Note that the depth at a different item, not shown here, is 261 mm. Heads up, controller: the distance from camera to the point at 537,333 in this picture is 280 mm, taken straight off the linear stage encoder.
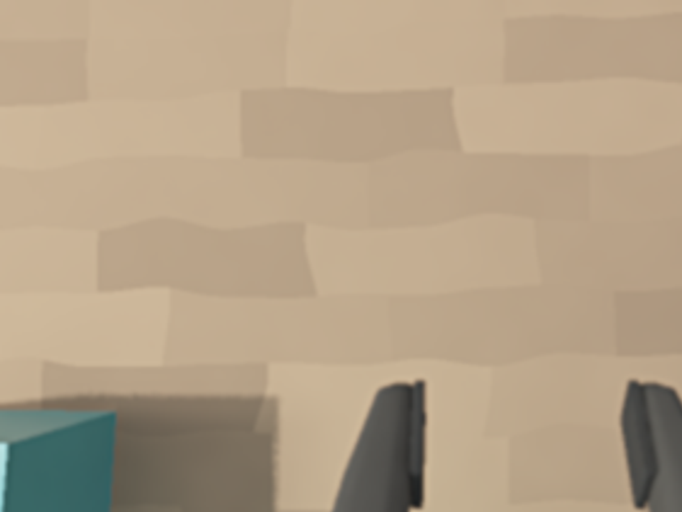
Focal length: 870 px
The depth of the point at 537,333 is 280 mm.
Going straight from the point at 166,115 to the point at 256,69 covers 35 mm.
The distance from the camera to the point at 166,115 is 312 mm.
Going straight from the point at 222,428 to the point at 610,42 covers 182 mm.
